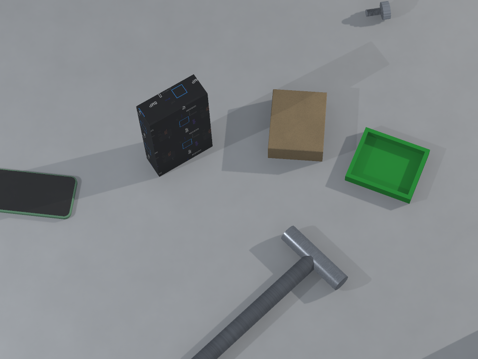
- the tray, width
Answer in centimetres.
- ~10 centimeters.
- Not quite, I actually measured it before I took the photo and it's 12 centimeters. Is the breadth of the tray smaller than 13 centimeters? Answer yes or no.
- Yes.
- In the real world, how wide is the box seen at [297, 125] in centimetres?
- ~10 centimeters.
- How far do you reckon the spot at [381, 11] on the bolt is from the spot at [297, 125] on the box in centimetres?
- ~29 centimeters.
